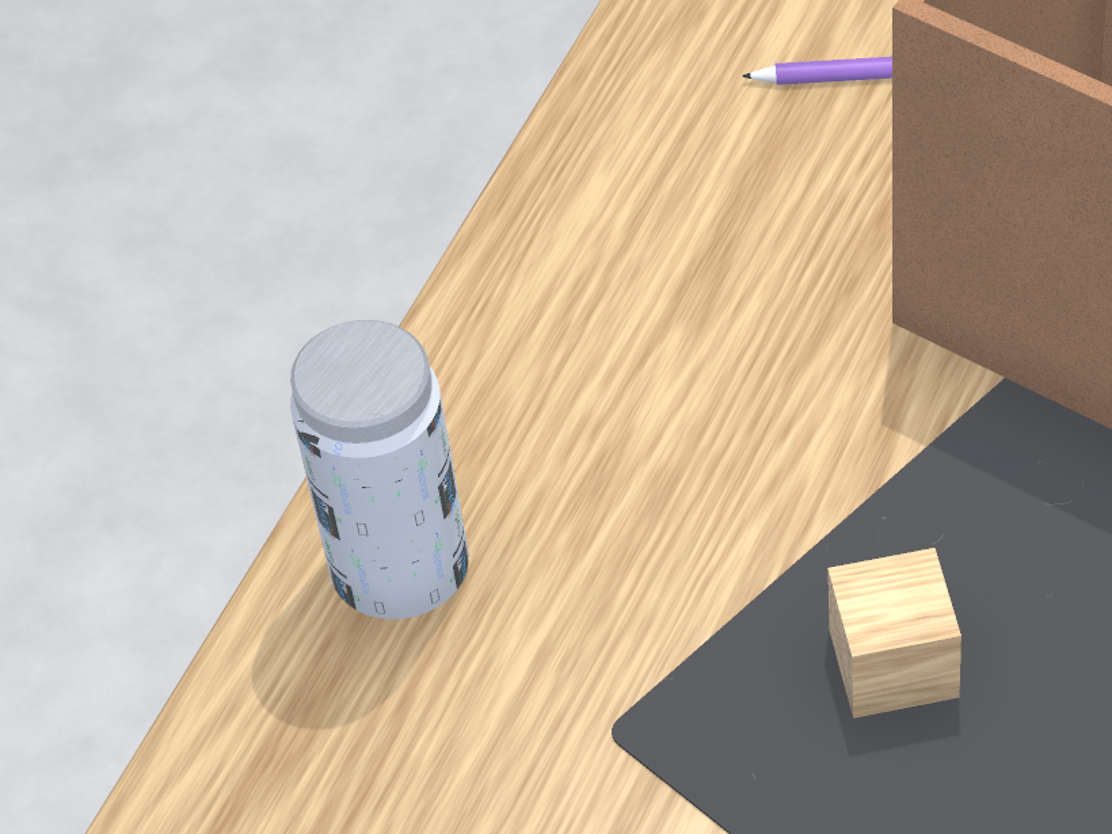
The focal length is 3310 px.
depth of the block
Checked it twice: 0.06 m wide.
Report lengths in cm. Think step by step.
Physical size ≈ 6.0 cm (as stated)
Endpoints: (834, 644), (955, 620)
Size in the image = sqrt((955 - 834)^2 + (644 - 620)^2) = 123 px
Distance = focal length * physical size / size in the image = 3310 * 6.0 / 123 = 161.5 cm
